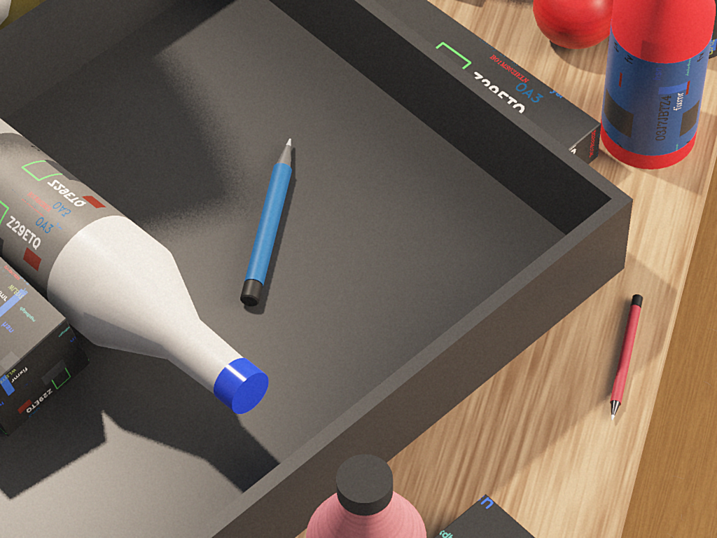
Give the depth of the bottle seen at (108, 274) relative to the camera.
144 centimeters.
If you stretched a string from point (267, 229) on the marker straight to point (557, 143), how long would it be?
20 centimeters.
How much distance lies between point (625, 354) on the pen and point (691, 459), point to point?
73 centimeters.
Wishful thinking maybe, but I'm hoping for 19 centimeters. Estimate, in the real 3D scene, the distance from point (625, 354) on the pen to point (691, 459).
73 centimeters.
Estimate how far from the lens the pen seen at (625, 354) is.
150 centimeters.
